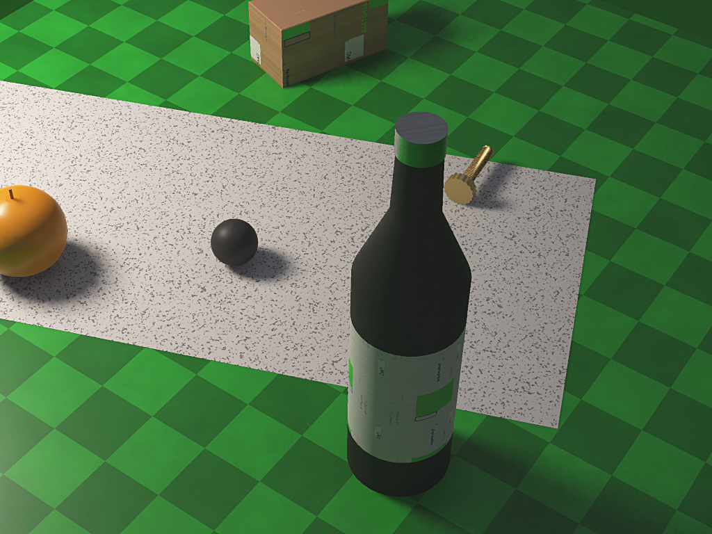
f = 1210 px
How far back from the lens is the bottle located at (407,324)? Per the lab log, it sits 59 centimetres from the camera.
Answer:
59 centimetres
